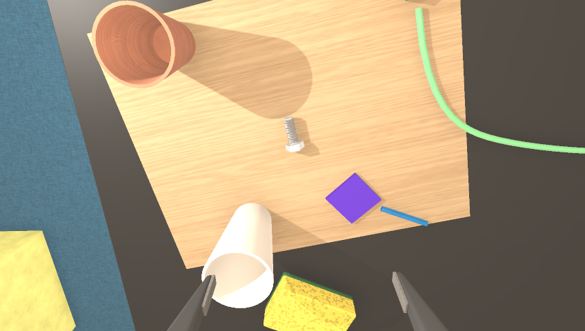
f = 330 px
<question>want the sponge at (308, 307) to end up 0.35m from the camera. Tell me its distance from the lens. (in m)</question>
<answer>0.436m</answer>
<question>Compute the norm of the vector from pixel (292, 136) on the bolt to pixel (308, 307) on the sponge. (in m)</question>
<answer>0.229m</answer>
